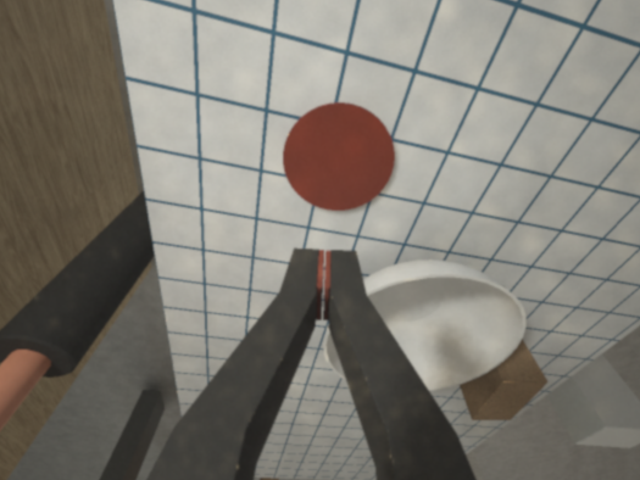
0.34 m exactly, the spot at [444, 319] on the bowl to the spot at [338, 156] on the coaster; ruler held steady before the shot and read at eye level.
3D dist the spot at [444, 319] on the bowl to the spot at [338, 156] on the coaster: 0.34 m
